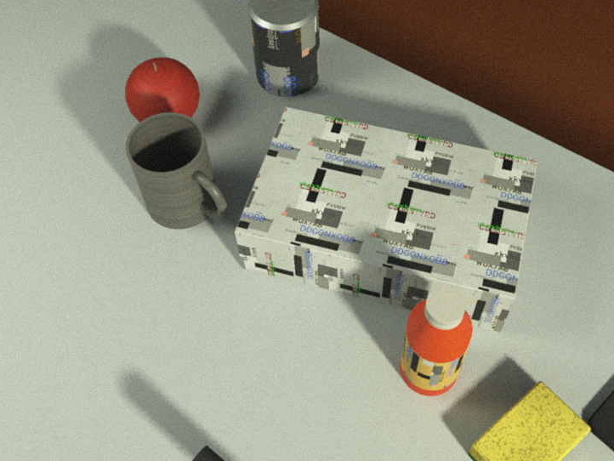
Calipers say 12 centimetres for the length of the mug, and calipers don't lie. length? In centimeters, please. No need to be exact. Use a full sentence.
The true length of the mug, not its pixel size, is 12 centimetres.

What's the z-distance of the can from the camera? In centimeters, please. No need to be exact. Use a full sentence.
The z-distance from the camera to the can is 83 centimetres.

